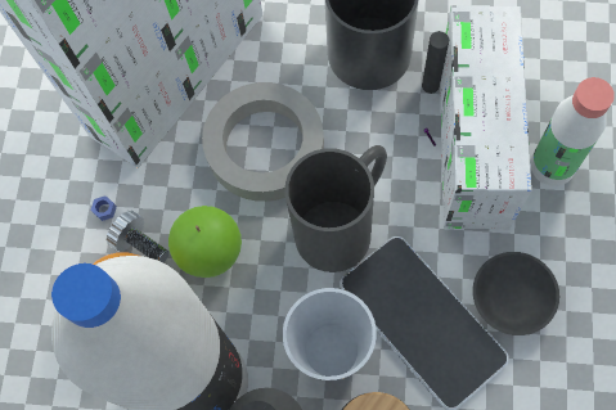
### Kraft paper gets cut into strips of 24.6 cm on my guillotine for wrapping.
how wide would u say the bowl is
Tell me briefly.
The width across the bowl works out to 7.5 cm.

